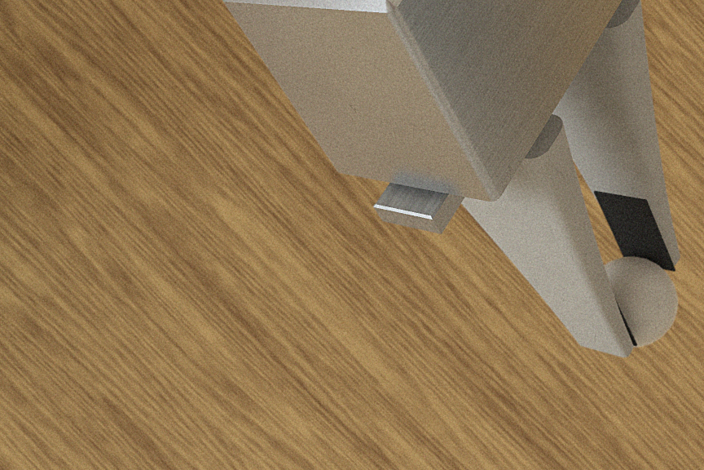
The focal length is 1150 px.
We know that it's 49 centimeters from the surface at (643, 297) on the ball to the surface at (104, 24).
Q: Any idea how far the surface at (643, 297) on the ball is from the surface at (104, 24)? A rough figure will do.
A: 49 centimeters
